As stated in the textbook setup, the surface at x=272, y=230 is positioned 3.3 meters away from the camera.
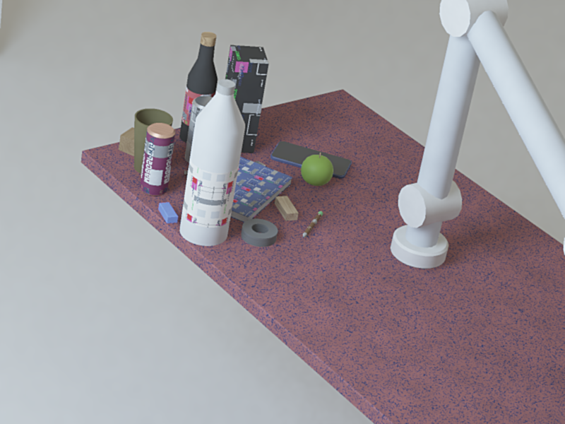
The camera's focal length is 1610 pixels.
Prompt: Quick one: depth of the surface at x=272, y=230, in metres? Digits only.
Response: 3.3

